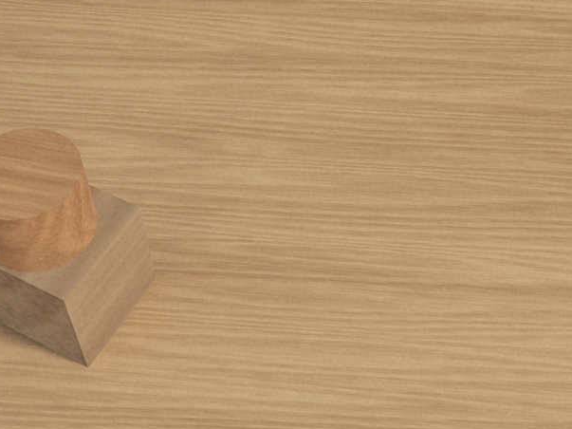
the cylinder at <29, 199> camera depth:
25.3cm
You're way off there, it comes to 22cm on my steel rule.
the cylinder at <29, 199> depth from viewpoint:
22cm
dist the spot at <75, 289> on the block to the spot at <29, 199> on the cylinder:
2.3cm
